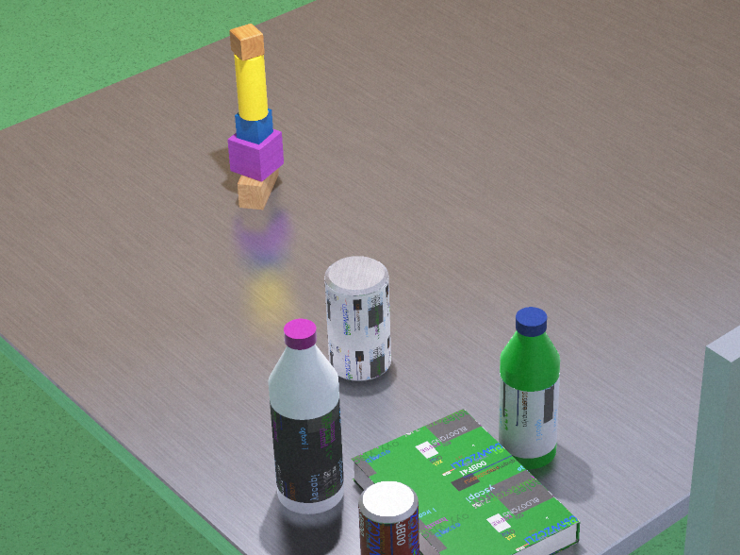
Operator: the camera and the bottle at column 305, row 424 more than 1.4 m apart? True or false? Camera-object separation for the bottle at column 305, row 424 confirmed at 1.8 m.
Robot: true
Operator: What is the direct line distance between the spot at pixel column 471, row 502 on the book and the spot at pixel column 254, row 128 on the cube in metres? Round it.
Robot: roughly 0.6 m
